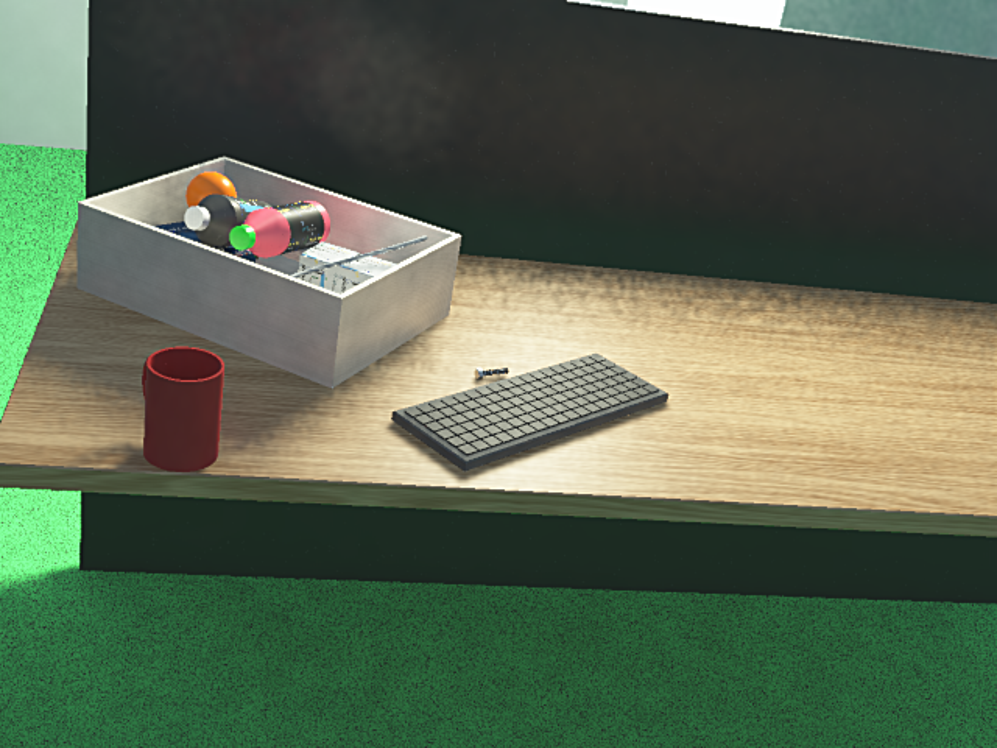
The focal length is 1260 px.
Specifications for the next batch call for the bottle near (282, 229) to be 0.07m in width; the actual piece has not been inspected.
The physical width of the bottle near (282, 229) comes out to 0.06m.
